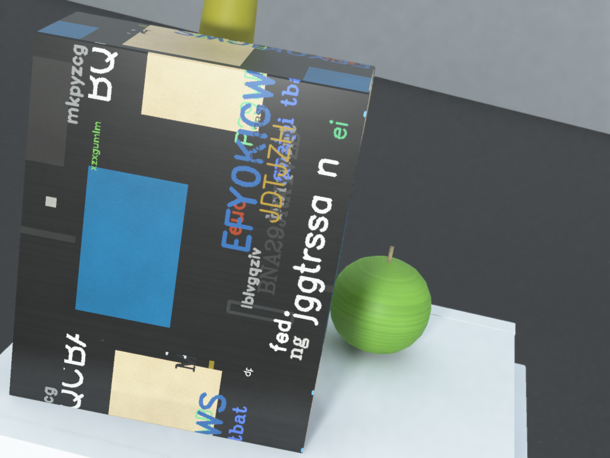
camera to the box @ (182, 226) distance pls 20.4 inches
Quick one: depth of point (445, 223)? 107.2 inches
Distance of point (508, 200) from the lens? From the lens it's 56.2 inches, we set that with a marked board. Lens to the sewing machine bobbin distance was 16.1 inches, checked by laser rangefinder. 56.2 inches
